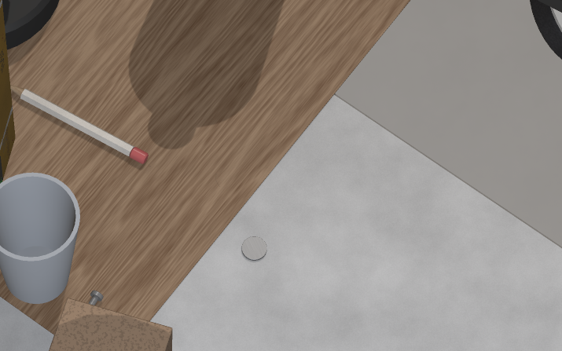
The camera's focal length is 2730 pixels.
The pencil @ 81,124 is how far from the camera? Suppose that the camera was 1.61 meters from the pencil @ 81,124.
The distance between the lens and the pencil @ 81,124 is 1.61 meters.
